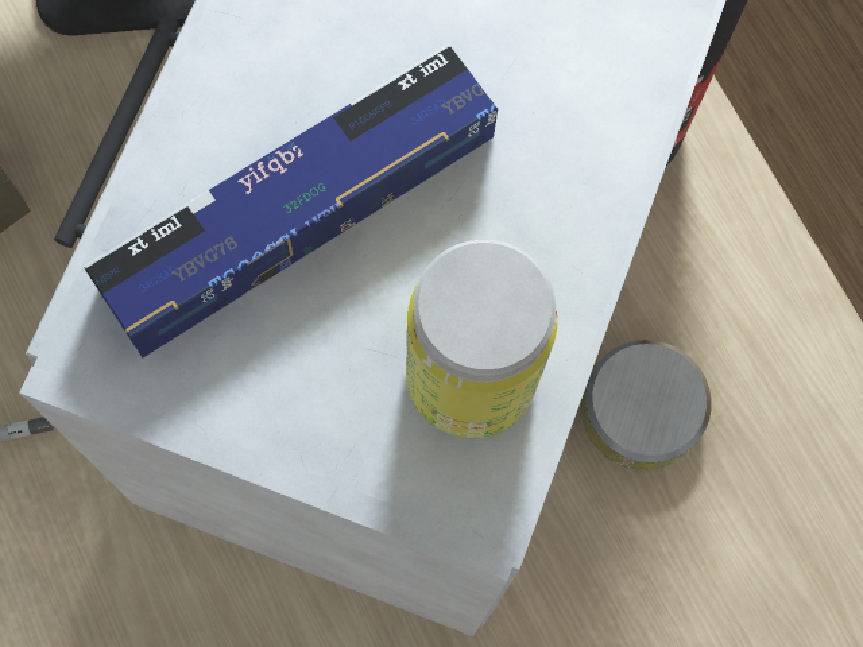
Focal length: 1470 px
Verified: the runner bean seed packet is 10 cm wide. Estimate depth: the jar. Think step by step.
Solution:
Physical span ≈ 6.1 cm
Opposite edges: (407, 339), (554, 339)
Span in pixels = 554 - 407 = 147 px
Depth = focal length × physical span / span in pixels = 1470 × 6.1 / 147 = 61.0 cm
